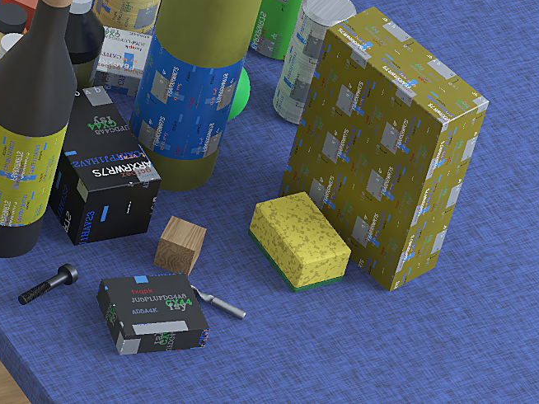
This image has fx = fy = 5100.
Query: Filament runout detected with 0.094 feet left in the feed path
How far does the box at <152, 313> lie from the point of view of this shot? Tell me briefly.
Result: The camera is 15.1 feet from the box at <152, 313>.
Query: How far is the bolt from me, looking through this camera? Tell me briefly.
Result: The depth is 15.2 feet.
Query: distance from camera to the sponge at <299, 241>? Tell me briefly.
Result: Roughly 15.4 feet.
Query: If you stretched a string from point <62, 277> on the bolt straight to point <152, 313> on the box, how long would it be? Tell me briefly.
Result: About 0.3 feet, straight-line.
